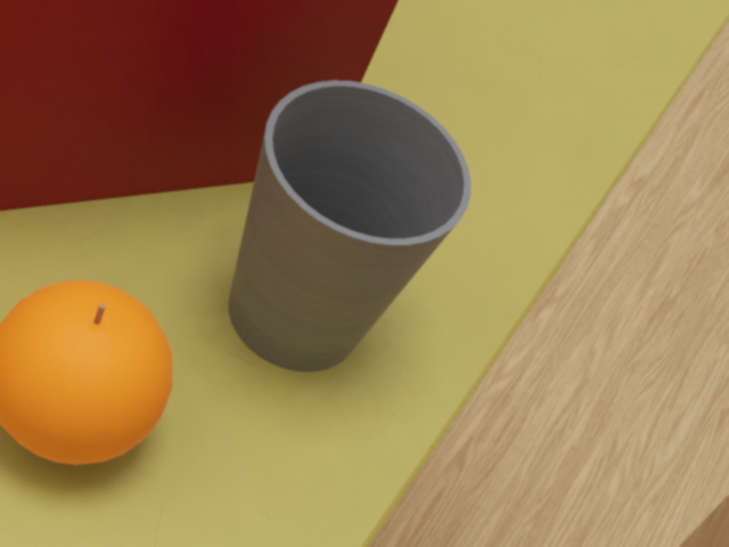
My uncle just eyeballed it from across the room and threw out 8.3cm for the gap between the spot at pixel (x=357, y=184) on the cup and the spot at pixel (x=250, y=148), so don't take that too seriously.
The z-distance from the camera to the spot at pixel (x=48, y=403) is 57cm.
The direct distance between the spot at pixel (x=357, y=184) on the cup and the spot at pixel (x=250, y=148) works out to 6.4cm.
